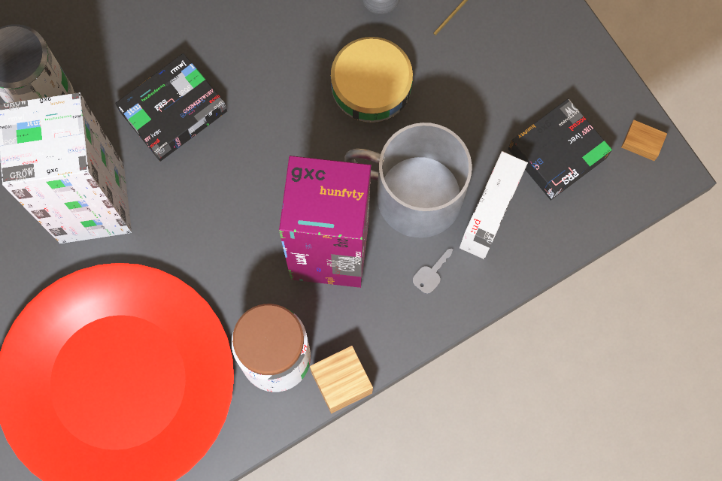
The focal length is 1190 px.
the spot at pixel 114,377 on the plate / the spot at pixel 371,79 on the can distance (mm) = 398
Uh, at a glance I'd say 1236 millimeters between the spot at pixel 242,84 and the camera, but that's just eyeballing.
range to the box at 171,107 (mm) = 1219
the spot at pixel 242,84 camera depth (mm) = 1257
